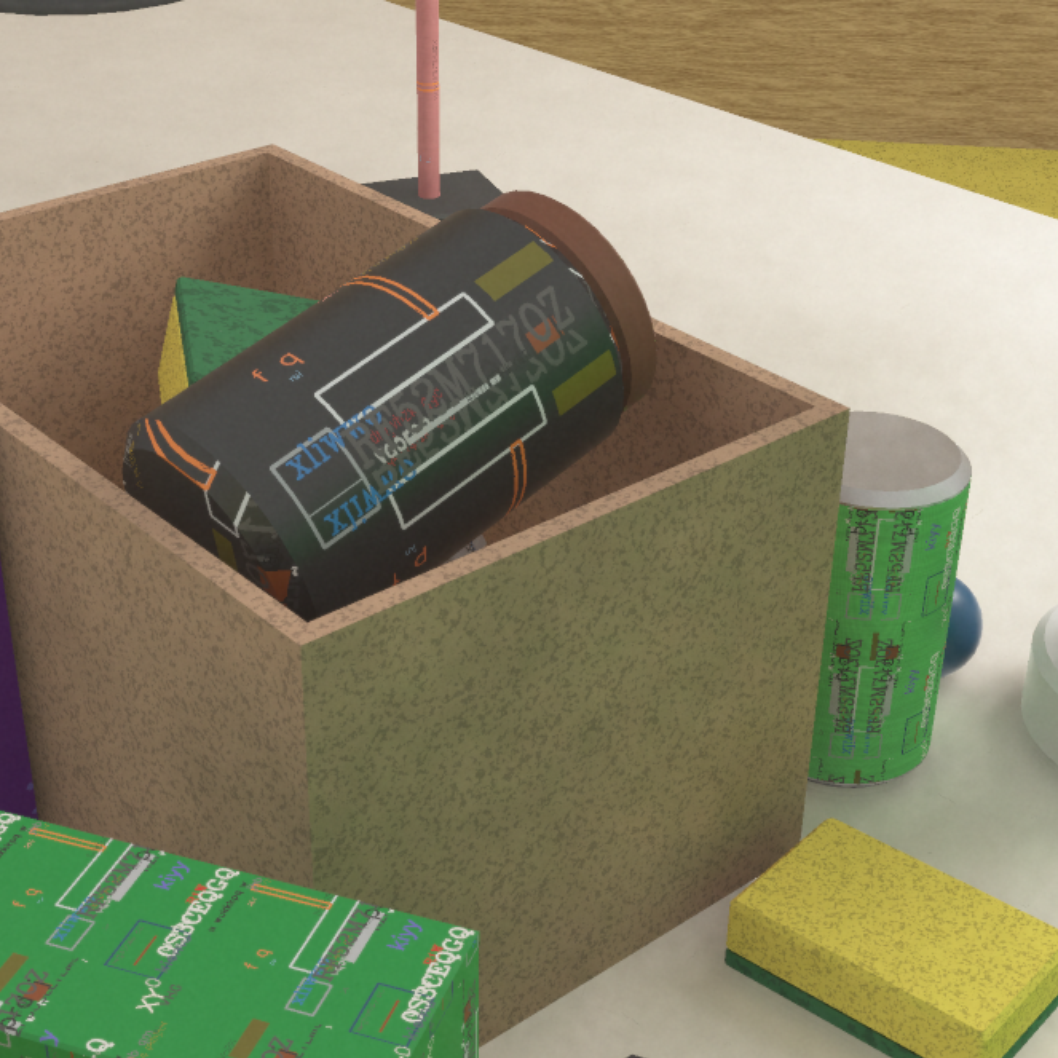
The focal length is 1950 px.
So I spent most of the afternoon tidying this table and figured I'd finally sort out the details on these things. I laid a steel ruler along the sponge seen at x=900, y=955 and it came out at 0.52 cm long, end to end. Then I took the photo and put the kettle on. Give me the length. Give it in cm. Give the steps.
0.52 cm can't be right, so I'll go by the picture.
Distance ≈ 60.2 cm
Opposite edges: (763, 874), (1038, 1028)
Apparent size = √((1038 - 763)² + (1028 - 874)²) = 315 px
Real size = distance · apparent size / focal length = 60.2 · 315 / 1950 = 9.7 cm
